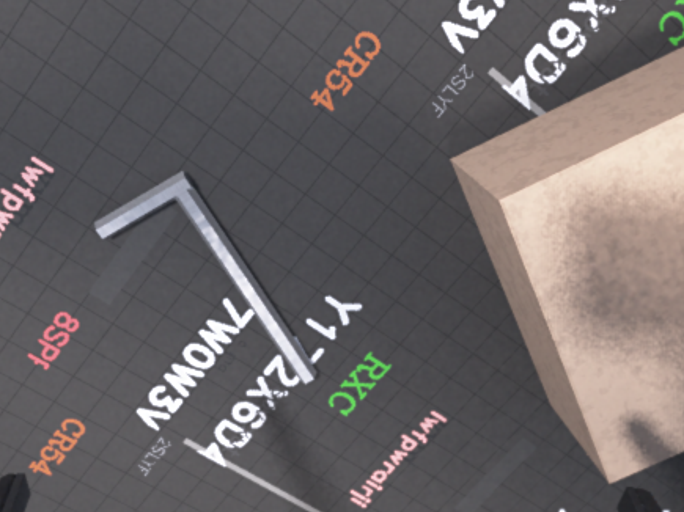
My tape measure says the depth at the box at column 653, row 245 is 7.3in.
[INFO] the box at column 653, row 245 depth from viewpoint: 7.3in.
